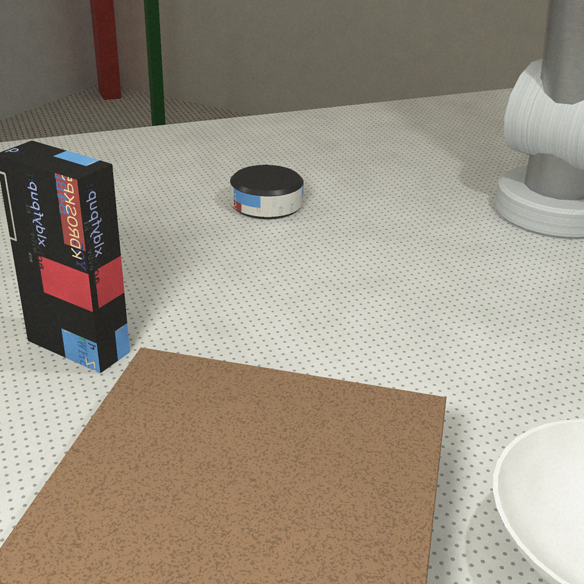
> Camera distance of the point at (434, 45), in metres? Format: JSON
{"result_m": 3.123}
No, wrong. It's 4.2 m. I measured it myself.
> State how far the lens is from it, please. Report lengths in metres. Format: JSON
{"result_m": 4.2}
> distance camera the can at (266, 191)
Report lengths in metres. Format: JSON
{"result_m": 1.188}
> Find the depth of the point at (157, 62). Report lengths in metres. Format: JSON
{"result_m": 3.77}
